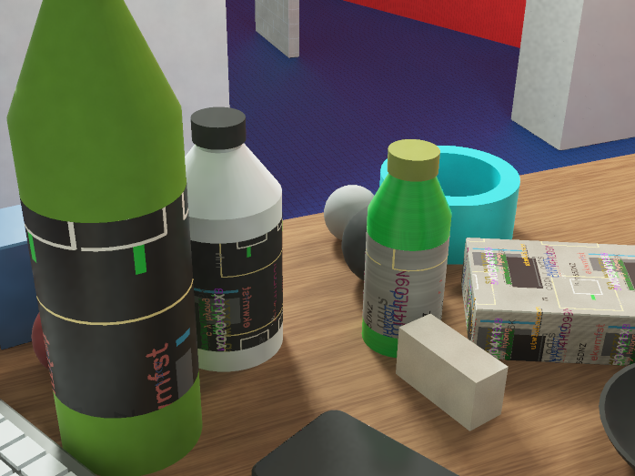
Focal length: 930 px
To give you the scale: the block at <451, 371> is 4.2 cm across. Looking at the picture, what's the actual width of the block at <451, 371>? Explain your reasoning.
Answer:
Physical span ~ 4.2 cm (your figure)
No estimate is needed, so the answer is 4.2 cm.
